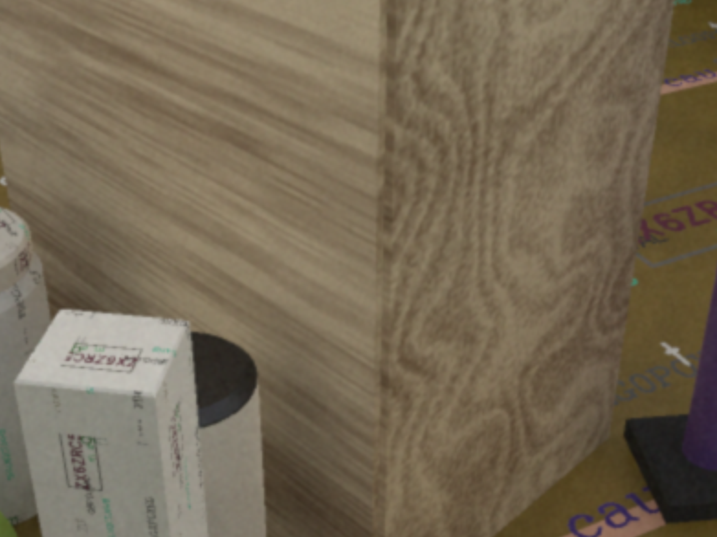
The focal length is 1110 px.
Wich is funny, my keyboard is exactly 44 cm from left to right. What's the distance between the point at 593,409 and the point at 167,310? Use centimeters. 20.8
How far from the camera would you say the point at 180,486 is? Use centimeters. 32.4
